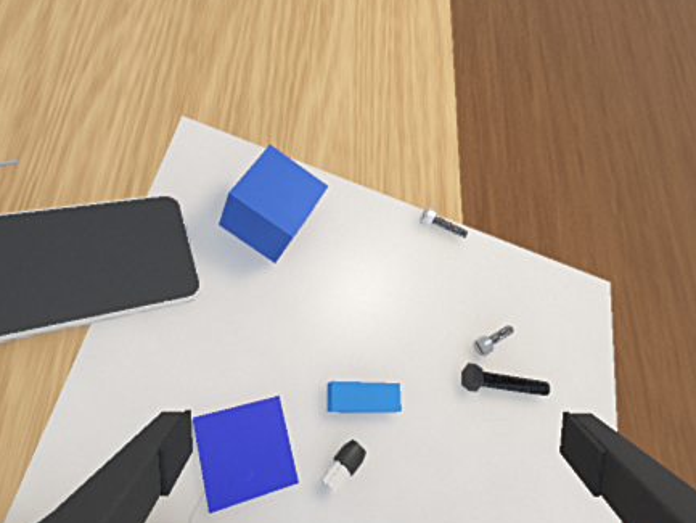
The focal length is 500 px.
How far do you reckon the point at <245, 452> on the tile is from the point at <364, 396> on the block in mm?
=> 85
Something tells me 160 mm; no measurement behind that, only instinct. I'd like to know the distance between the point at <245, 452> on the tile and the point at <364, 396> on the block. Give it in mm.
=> 85
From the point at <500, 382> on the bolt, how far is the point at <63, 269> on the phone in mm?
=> 310
